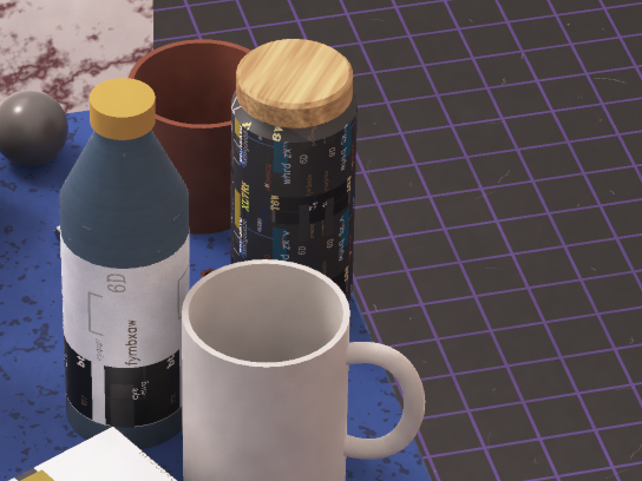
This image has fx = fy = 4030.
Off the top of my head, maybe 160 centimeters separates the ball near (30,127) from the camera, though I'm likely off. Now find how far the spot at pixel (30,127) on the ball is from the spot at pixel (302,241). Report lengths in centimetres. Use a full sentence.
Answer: As the crow flies, the spot at pixel (30,127) on the ball to the spot at pixel (302,241) is 19 centimeters.
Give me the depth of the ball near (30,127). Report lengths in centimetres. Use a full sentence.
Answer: Seen from the camera, the ball near (30,127) lies at a depth of 208 centimeters.
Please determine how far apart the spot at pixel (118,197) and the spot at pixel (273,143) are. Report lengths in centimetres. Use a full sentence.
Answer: The spot at pixel (118,197) and the spot at pixel (273,143) are 11 centimeters apart.
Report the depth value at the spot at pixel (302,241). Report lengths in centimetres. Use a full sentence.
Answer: Seen from the camera, the spot at pixel (302,241) lies at a depth of 196 centimeters.
